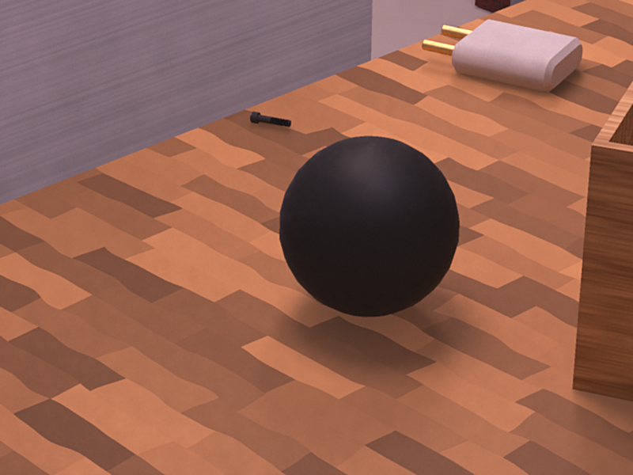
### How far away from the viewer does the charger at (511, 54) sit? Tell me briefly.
In camera coordinates, the charger at (511, 54) has a depth of 879 millimetres.

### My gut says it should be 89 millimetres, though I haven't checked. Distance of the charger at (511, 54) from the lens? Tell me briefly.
The charger at (511, 54) sits 879 millimetres from the camera.

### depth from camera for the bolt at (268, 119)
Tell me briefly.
The camera is separated from the bolt at (268, 119) by 846 millimetres.

